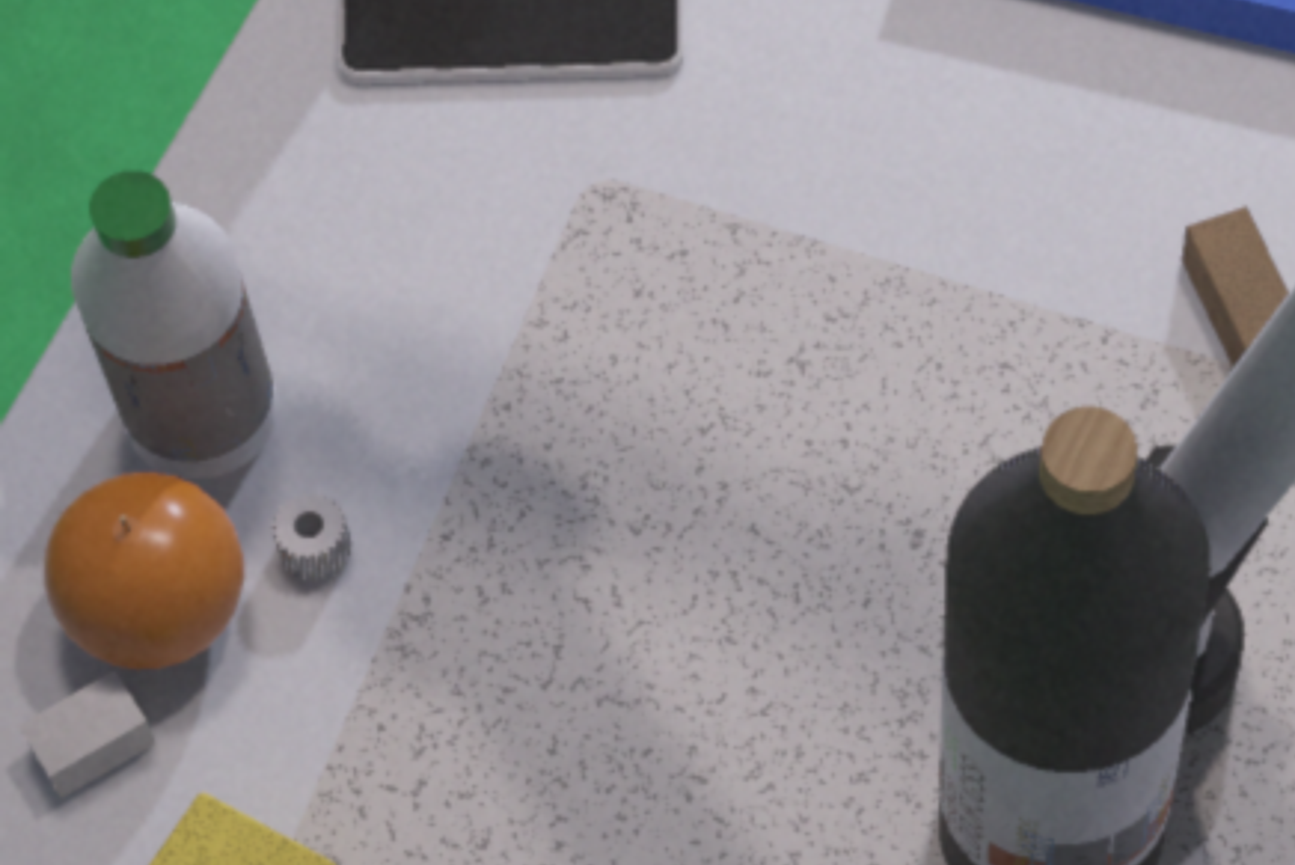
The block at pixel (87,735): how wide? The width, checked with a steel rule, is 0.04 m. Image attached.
0.04 m
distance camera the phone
approx. 1.56 m
